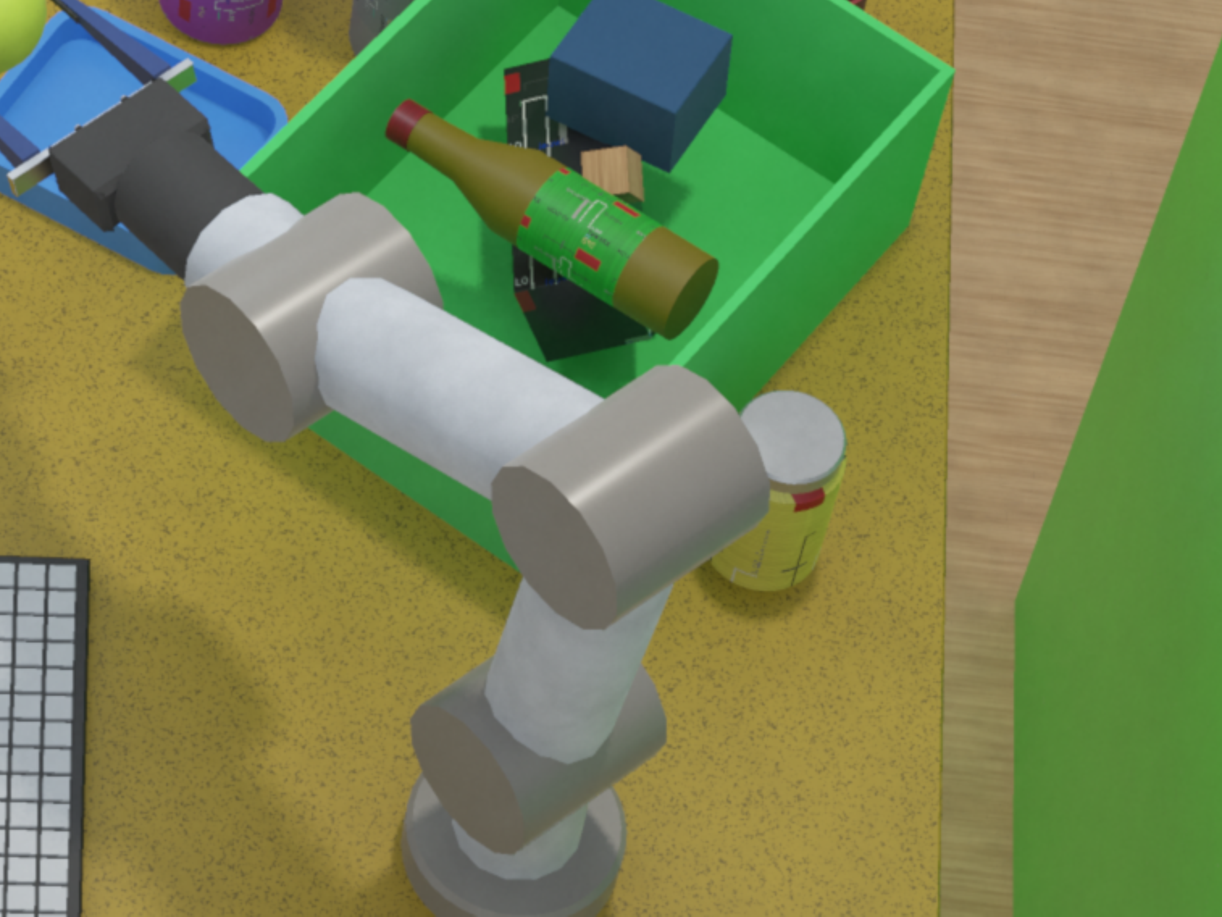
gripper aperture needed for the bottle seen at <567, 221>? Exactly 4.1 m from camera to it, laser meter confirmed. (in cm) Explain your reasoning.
Depth: about 410.0 cm (from the question)
Edge pixels: (523, 249), (572, 169)
Size in pixels = sqrt((572 - 523)^2 + (249 - 169)^2) = 94 px
Focal length: about 4920 px
Real size = depth * size in pixels / focal length = 410.0 * 94 / 4920 = 7.8 cm
